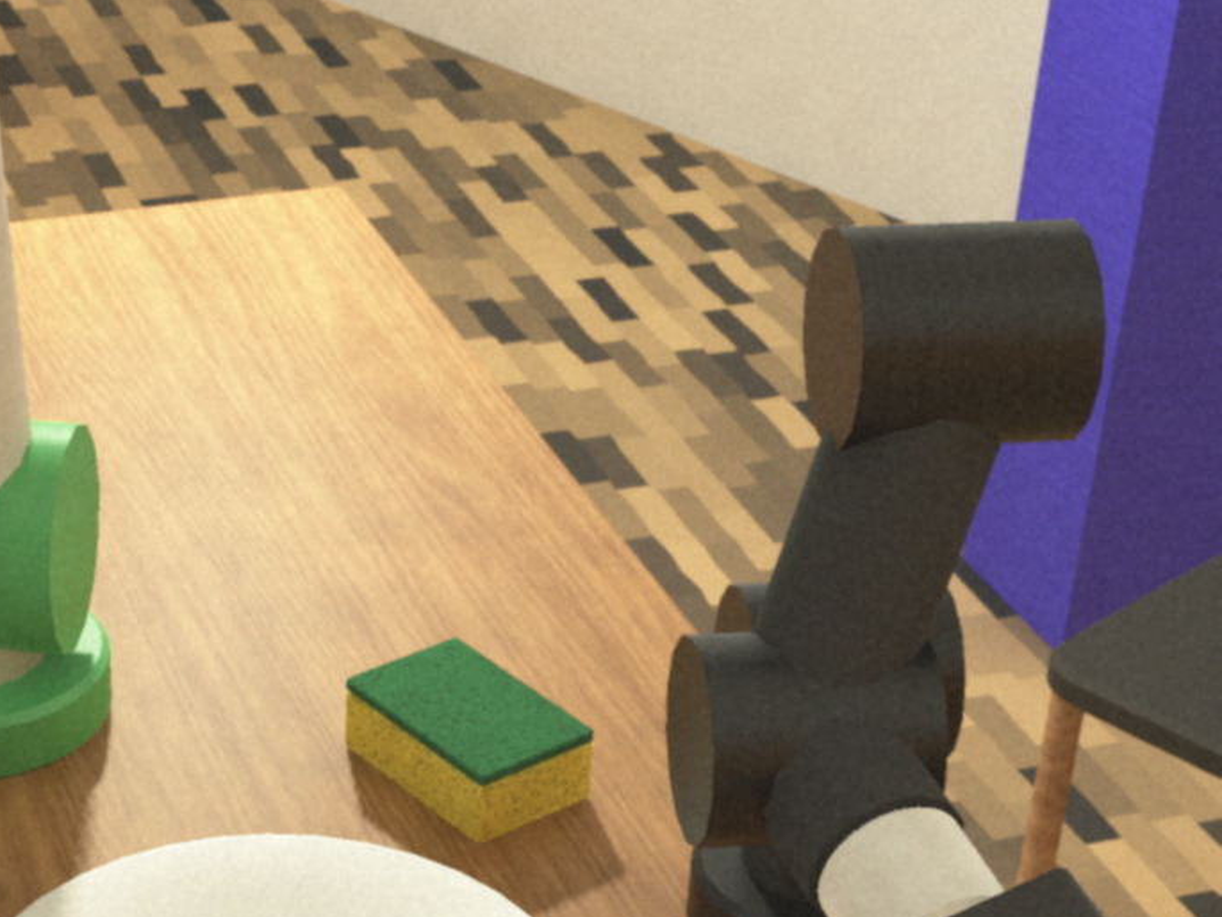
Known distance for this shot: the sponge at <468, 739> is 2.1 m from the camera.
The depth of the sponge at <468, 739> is 2.1 m.
